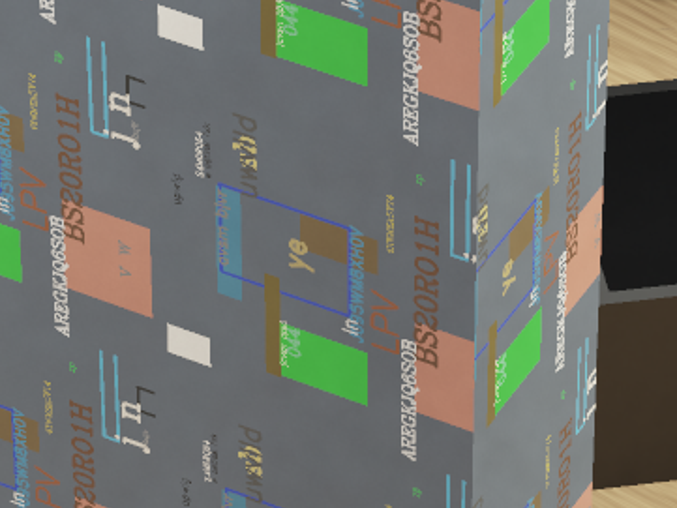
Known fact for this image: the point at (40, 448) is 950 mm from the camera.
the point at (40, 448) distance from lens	950 mm.
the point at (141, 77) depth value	883 mm.
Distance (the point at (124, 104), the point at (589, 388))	105 mm.
